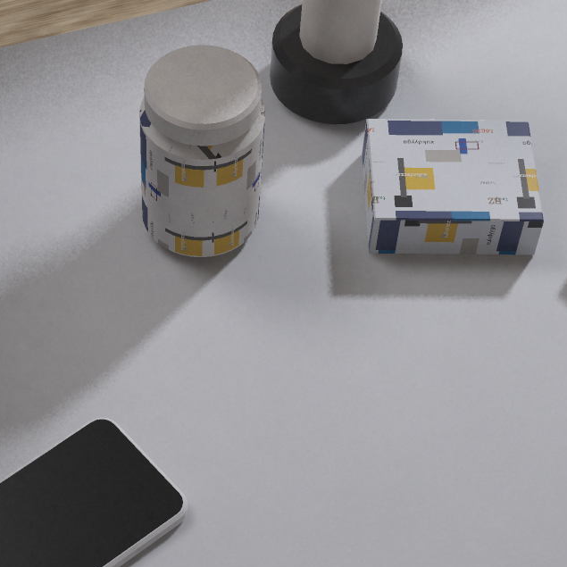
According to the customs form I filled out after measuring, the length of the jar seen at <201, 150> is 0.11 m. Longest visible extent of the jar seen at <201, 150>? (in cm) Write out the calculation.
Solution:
True size ≈ 11.0 cm (given)
No estimate is needed, so the answer is 11.0 cm.
